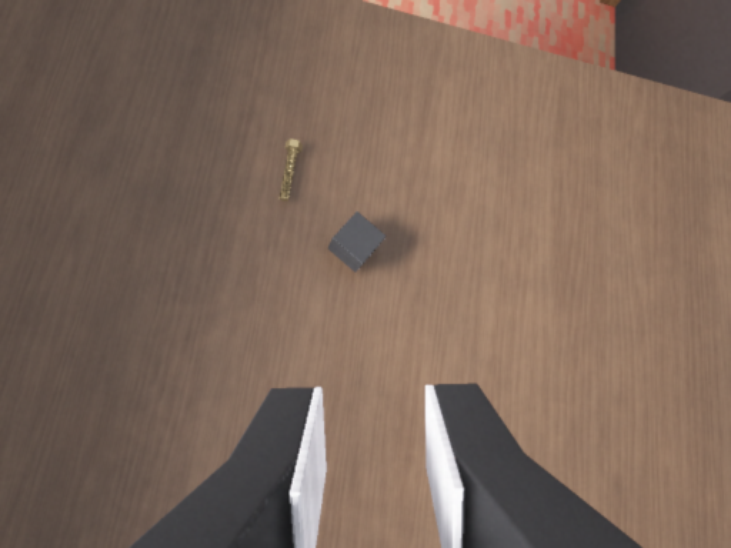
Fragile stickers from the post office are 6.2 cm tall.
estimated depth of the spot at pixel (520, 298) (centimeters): 42.9
